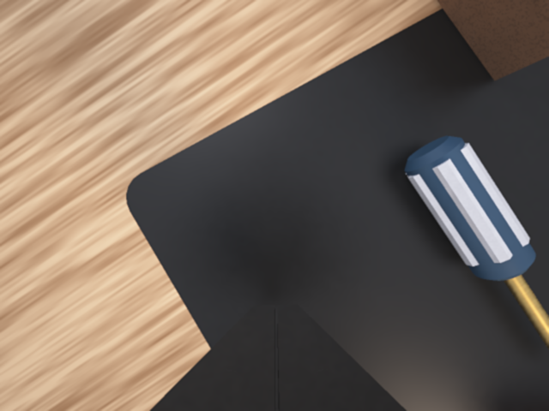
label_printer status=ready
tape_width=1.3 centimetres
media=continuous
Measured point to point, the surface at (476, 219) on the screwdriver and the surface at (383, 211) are 3.2 centimetres apart.
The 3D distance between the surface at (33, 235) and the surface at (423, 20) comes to 18 centimetres.
